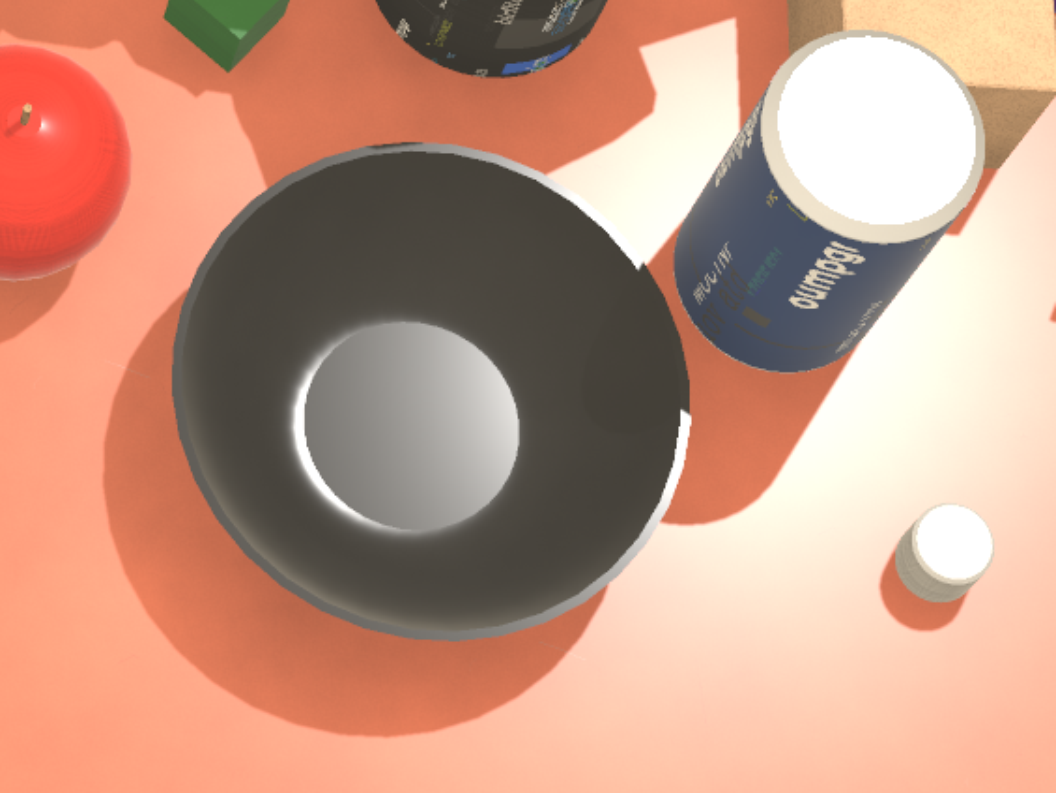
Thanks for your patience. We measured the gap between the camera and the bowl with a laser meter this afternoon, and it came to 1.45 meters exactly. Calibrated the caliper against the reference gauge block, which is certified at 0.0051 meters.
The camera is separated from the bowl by 1.45 meters.
